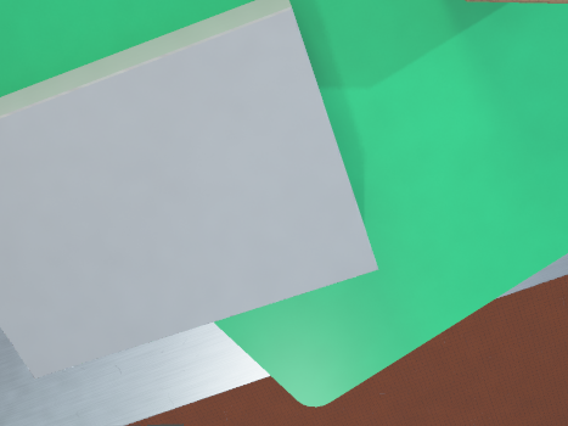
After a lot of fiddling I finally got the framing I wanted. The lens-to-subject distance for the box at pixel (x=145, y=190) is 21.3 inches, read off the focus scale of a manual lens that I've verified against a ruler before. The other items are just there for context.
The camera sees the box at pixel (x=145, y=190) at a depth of 21.3 inches.
